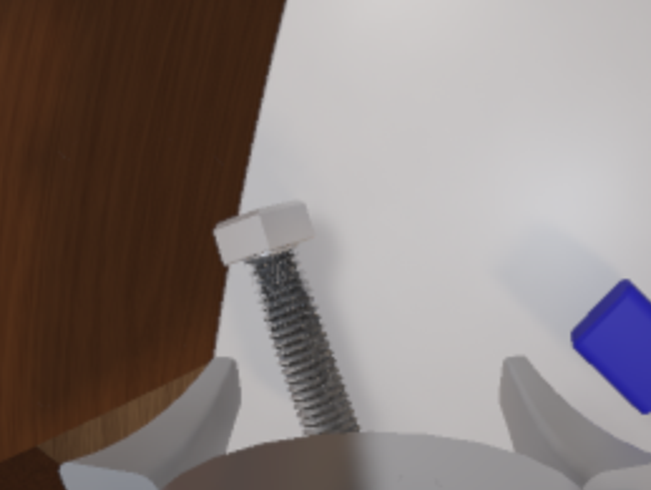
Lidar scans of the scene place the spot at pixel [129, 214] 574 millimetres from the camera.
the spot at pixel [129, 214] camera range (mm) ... 574
